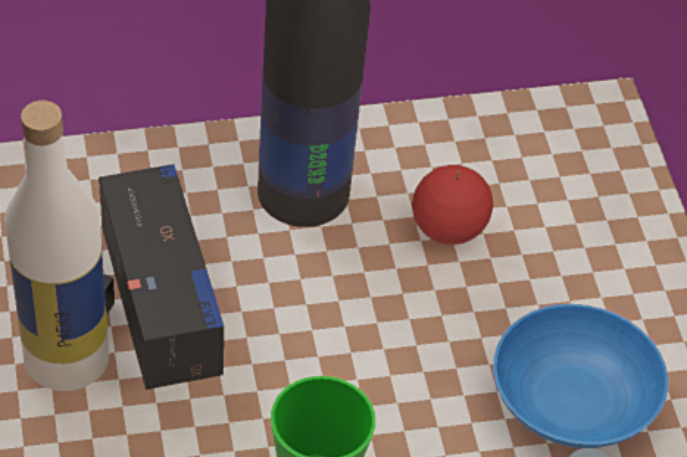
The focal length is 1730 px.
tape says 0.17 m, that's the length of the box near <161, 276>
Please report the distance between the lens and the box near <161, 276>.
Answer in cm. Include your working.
Physical size = 17.0 cm (as stated)
Opposite edges: (134, 170), (190, 380)
Apparent size = sqrt((190 - 134)**2 + (380 - 170)**2) = 217 px
Distance = focal length * physical size / apparent size = 1730 * 17.0 / 217 = 135.5 cm
